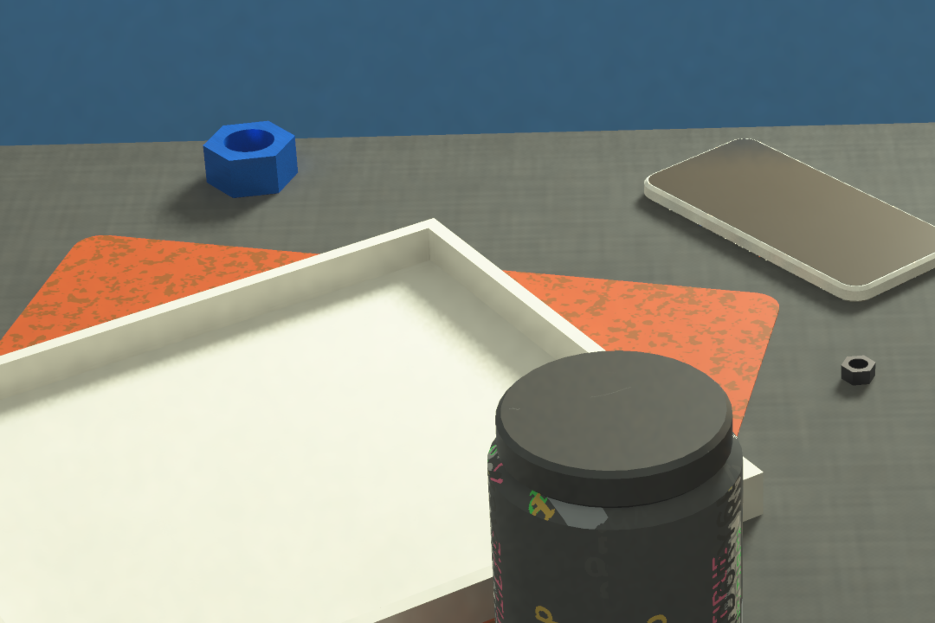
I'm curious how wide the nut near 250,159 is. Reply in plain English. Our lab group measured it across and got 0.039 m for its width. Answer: The physical width of the nut near 250,159 comes out to 0.039 m.
